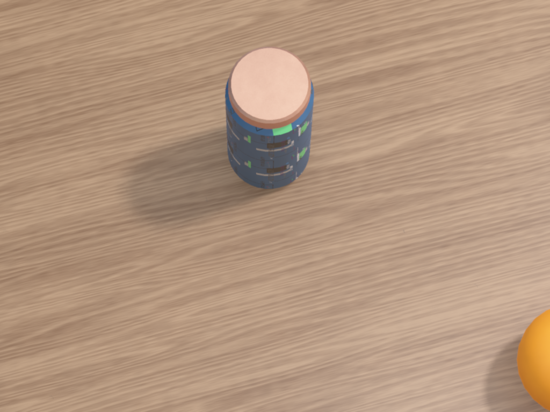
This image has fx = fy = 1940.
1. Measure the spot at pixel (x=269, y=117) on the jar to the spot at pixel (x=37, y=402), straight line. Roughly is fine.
28 centimeters.
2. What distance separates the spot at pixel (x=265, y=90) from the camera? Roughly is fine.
137 centimeters.
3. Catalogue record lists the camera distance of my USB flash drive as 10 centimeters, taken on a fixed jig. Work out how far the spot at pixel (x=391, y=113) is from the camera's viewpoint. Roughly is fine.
152 centimeters.
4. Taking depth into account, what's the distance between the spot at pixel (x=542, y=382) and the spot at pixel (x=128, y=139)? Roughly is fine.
37 centimeters.
